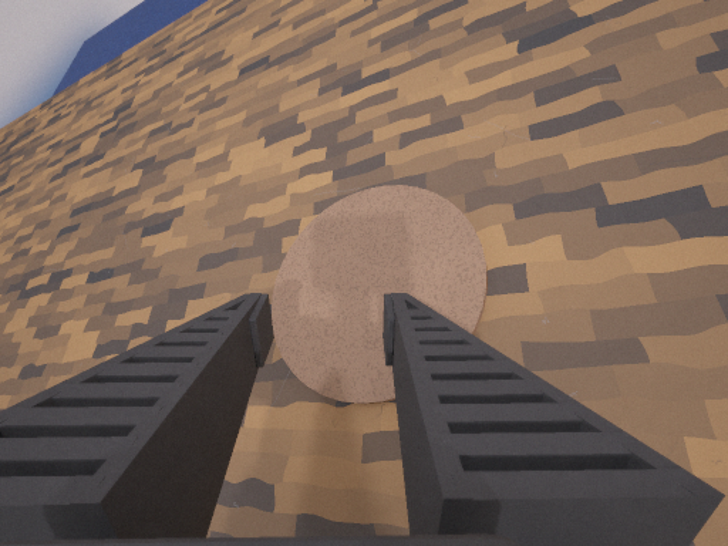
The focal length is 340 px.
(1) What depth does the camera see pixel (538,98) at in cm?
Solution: 16
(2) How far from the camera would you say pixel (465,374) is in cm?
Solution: 6.5
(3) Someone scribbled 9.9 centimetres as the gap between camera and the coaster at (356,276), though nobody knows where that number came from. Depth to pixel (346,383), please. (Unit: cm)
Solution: 13.8
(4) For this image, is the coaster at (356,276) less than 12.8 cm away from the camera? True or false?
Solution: false
